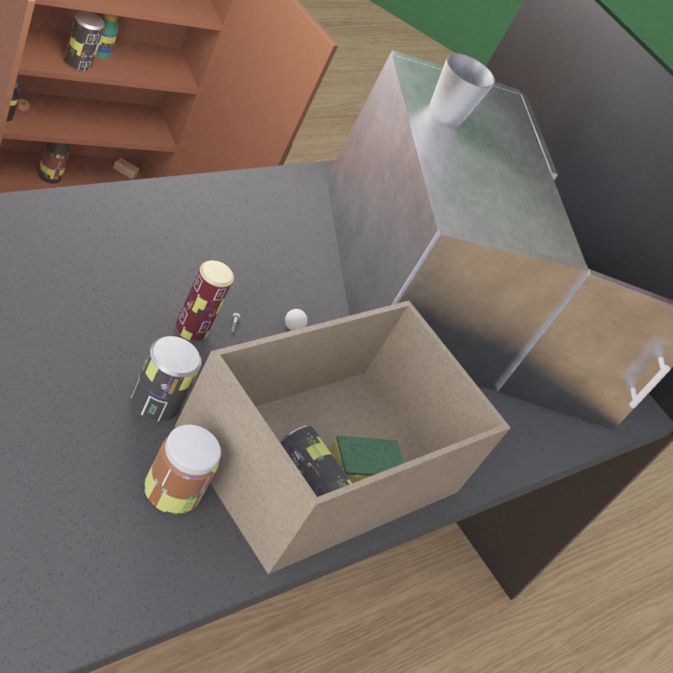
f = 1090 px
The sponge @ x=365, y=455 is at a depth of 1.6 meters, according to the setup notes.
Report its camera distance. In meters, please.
1.6
